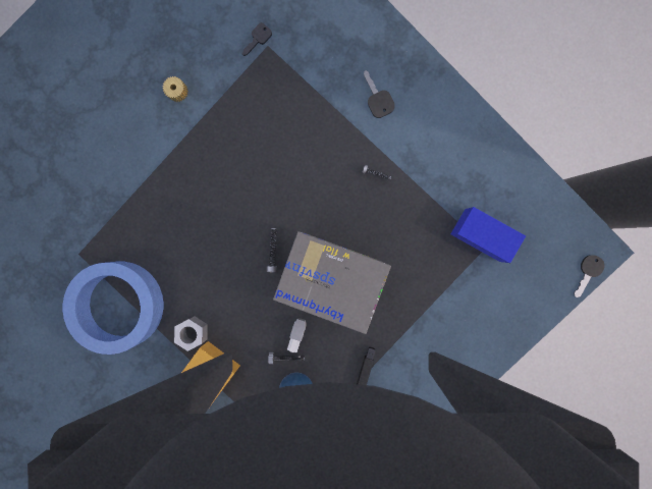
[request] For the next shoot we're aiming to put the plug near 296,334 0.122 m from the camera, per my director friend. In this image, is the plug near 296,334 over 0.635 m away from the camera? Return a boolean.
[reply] False
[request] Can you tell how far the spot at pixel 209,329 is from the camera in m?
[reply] 0.421 m.
